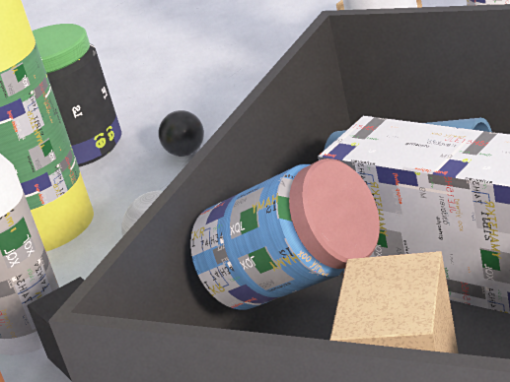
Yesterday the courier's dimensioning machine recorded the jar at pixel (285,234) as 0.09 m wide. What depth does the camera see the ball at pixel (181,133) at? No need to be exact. 1.39 m
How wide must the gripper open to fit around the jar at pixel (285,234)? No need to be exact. 0.09 m
